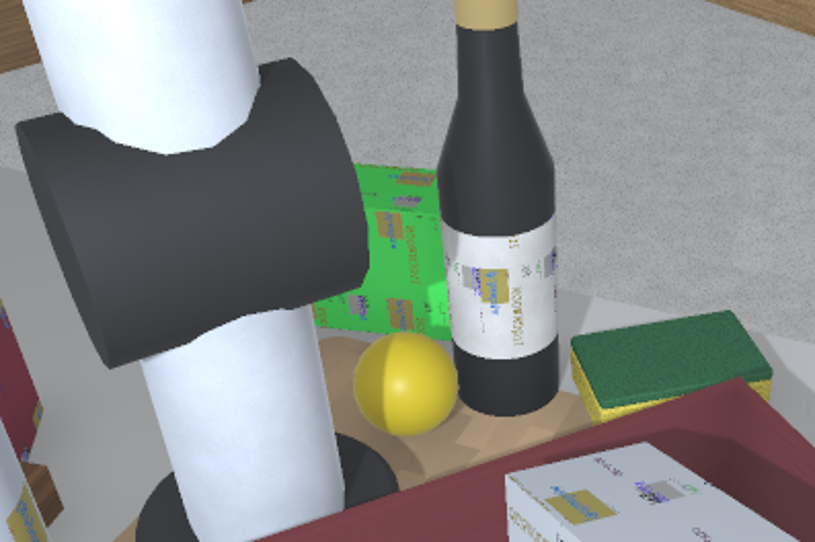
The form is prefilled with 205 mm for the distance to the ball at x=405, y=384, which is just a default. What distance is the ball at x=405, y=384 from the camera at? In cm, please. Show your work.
True size ≈ 5.4 cm
Opposite edges: (354, 384), (456, 384)
Apparent size = 456 - 354 = 102 px
Focal length ≈ 1150 px
Depth = focal length · true size / apparent size = 1150 · 5.4 / 102 = 60.9 cm
